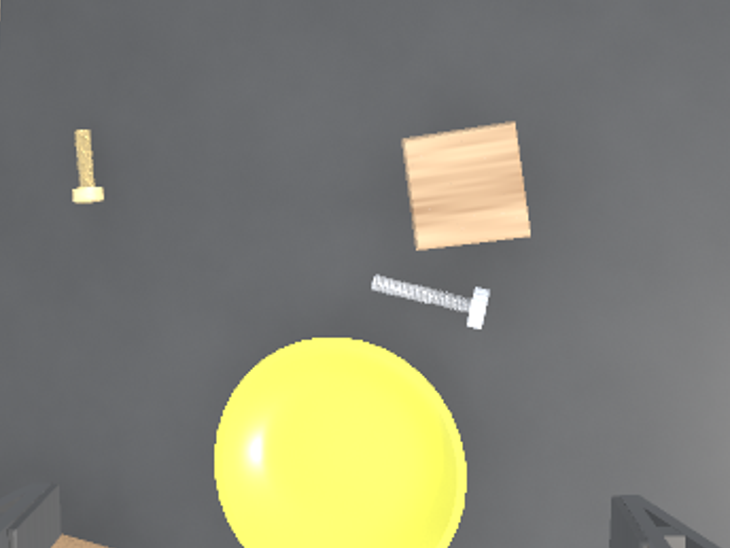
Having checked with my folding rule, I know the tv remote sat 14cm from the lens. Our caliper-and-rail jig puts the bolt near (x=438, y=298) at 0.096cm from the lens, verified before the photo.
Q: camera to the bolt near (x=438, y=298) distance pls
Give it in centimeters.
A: 0.096cm can't be right. It looks like about 23.5cm.
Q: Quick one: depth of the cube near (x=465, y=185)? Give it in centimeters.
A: 20.2cm.
